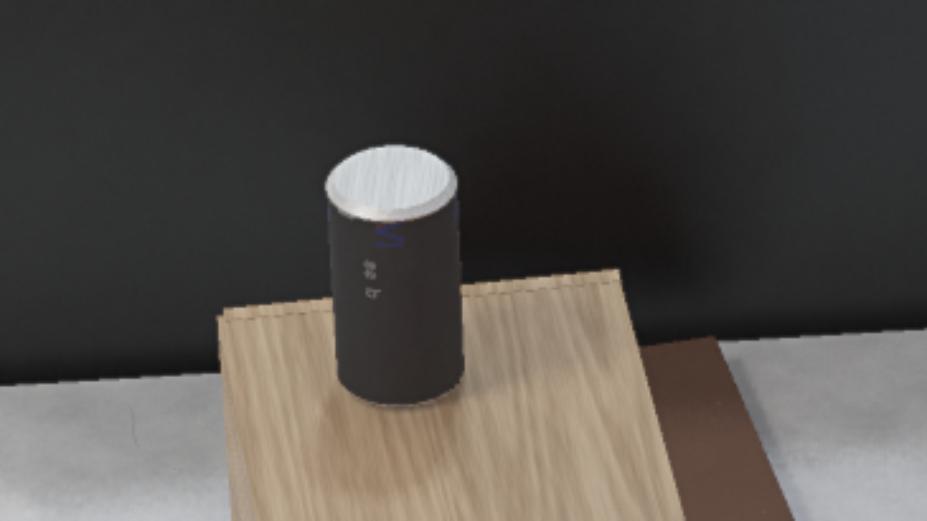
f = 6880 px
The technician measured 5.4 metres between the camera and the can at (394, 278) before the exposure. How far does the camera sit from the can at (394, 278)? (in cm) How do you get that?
Depth ≈ 540.0 cm (given)
So the depth is 540.0 cm.
